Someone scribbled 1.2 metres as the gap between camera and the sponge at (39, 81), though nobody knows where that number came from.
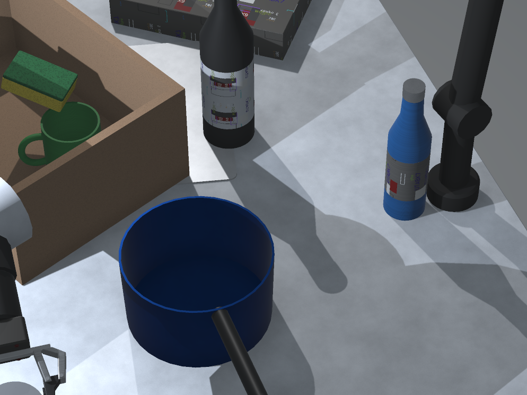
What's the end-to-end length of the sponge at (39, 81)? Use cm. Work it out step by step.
Depth ≈ 229.3 cm
Edge pixels: (7, 68), (70, 94)
Span in pixels = √((70 − 7)² + (94 − 68)²) = 68 px
Focal length ≈ 1630 px
Actual span = depth × span in pixels ÷ focal length = 229.3 × 68 ÷ 1630 = 9.6 cm
